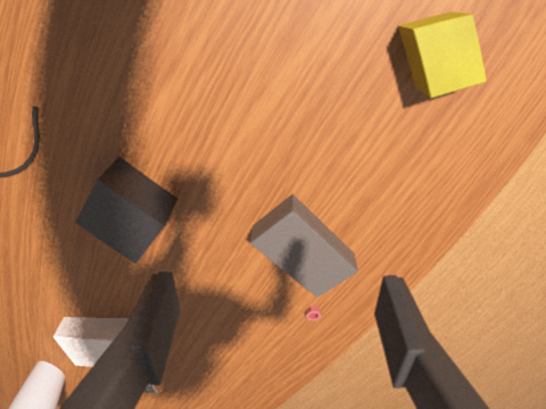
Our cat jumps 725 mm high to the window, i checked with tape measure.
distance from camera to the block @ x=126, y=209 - 239 mm
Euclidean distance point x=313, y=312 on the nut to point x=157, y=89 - 231 mm
